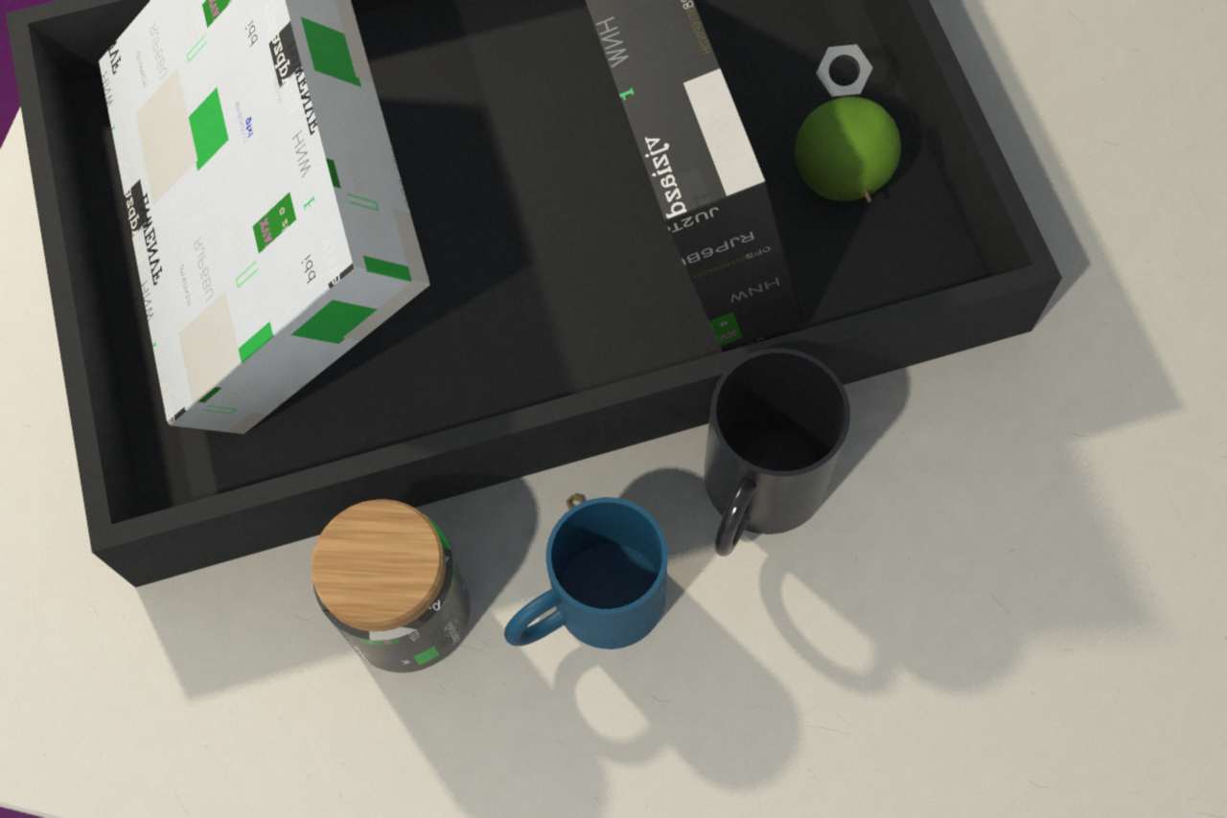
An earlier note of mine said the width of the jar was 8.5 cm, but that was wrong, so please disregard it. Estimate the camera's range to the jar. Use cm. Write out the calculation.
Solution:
True span ≈ 7.7 cm
Endpoints: (338, 630), (446, 540)
Apparent span = √((446 - 338)² + (630 - 540)²) = 141 px
Focal length ≈ 1410 px
Depth = focal length · true span / apparent span = 1410 · 7.7 / 141 = 77.0 cm
